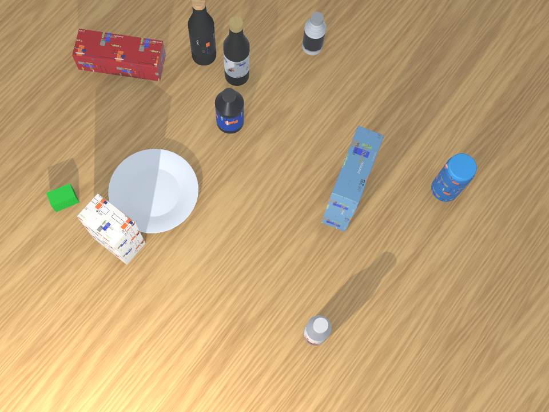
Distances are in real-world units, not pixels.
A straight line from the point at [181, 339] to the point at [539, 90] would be 1.06 m long.
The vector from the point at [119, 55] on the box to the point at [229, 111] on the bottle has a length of 0.31 m.
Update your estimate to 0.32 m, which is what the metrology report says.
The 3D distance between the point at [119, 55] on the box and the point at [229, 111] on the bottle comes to 0.32 m.
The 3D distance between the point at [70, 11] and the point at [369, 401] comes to 1.22 m.
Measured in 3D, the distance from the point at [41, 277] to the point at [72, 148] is 0.32 m.
